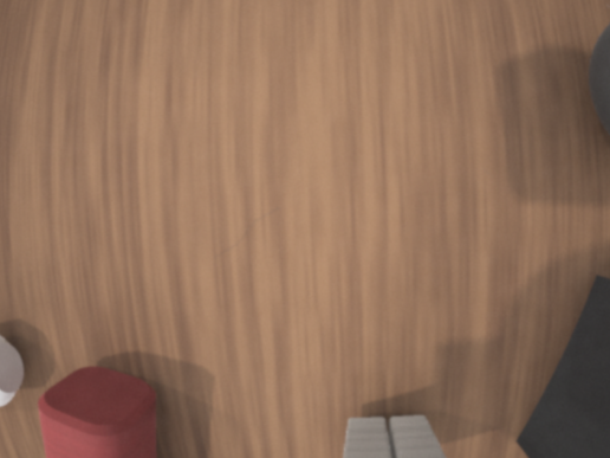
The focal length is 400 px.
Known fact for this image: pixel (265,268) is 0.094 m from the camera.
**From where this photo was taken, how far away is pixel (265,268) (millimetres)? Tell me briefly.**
Along the camera's viewing axis, pixel (265,268) is 94 millimetres out.

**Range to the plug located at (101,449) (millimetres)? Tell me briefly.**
The depth of the plug located at (101,449) is 70 millimetres.

